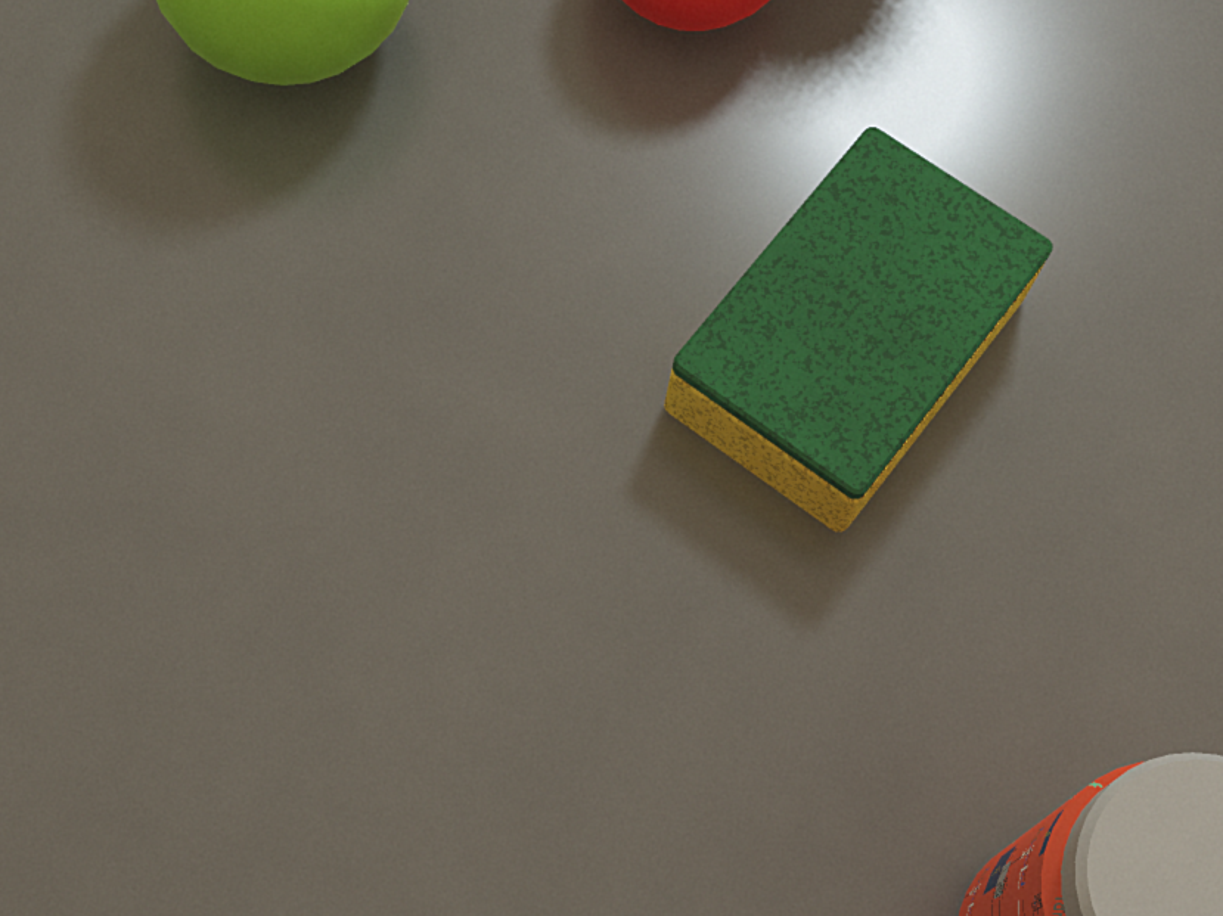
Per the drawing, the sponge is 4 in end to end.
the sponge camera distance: 21 in
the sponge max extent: 4 in
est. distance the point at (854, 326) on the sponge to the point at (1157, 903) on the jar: 7 in
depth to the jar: 16 in
